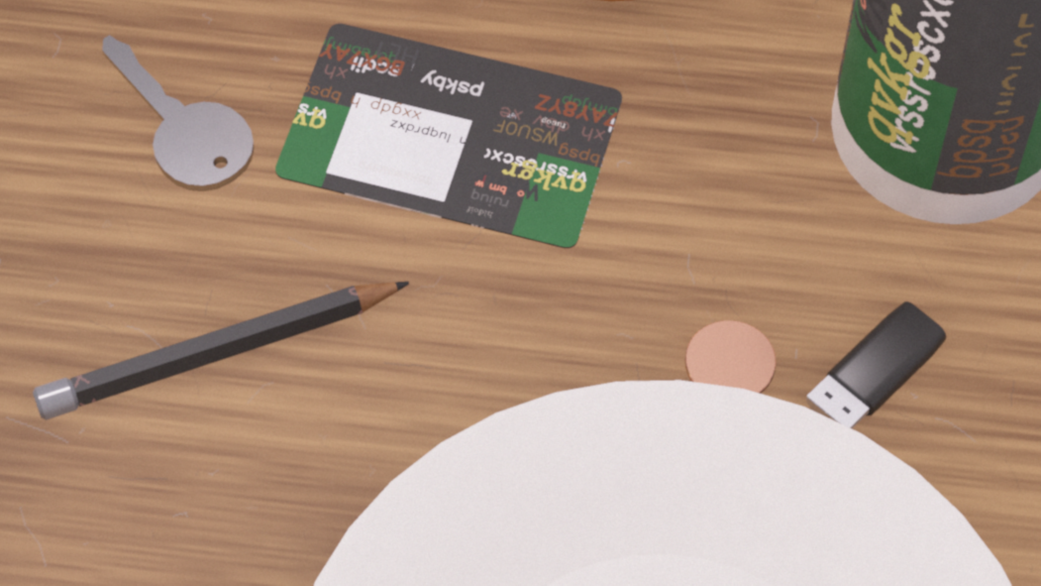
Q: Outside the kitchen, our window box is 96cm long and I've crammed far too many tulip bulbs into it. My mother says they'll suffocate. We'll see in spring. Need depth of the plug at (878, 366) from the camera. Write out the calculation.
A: Actual size ≈ 1.6 cm
Edge pixels: (855, 346), (897, 389)
Apparent size = √((897 − 855)² + (389 − 346)²) = 60 px
Focal length ≈ 2710 px
Distance from the camera = focal length × actual size / apparent size = 2710 × 1.6 / 60 = 72.3 cm
